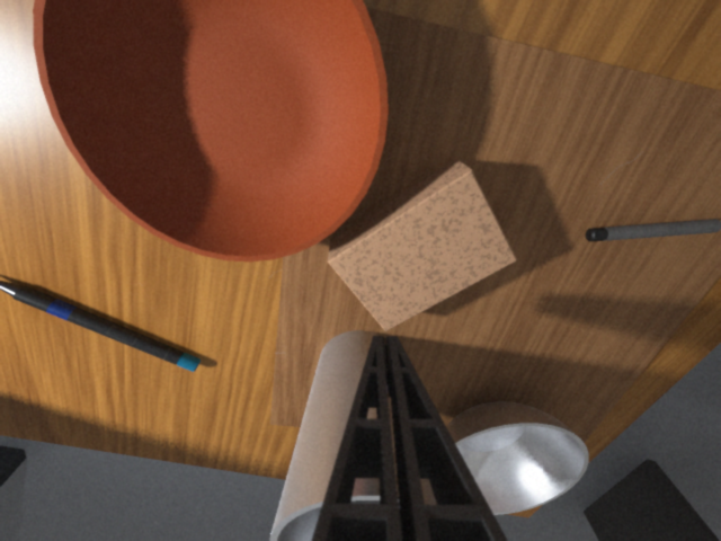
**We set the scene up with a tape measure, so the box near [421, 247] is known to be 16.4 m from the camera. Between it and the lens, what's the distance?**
I think there's been a mix-up: it looks like 16.4 cm, not 16.4 m.

